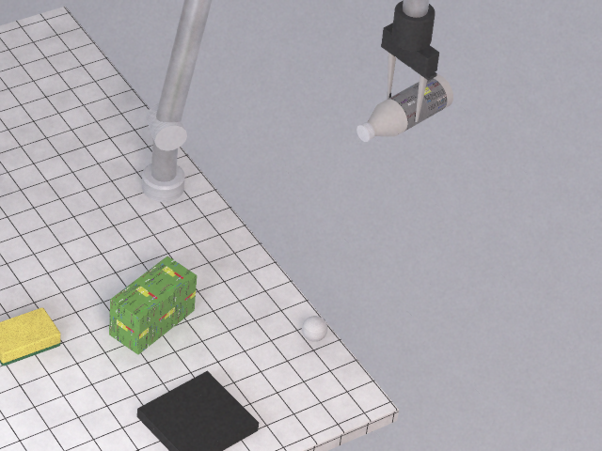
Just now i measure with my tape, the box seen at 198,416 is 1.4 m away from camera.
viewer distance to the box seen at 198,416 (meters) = 1.4
